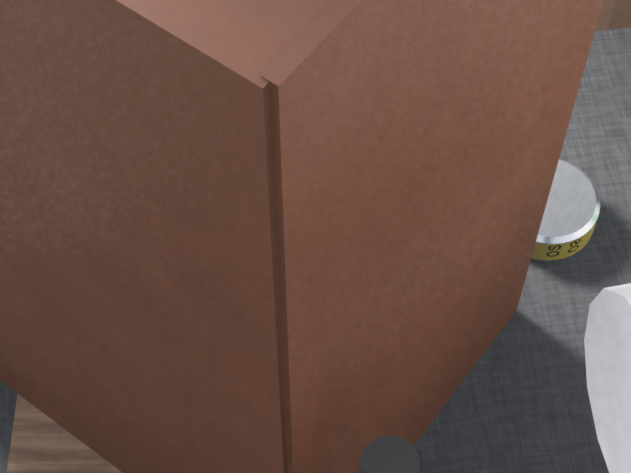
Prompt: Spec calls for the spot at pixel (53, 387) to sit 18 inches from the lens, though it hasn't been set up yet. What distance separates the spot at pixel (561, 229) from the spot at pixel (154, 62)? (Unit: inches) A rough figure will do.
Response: About 25 inches

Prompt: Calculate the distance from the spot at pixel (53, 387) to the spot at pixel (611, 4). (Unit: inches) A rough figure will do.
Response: About 36 inches

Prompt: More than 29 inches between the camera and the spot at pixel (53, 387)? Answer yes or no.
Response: Yes

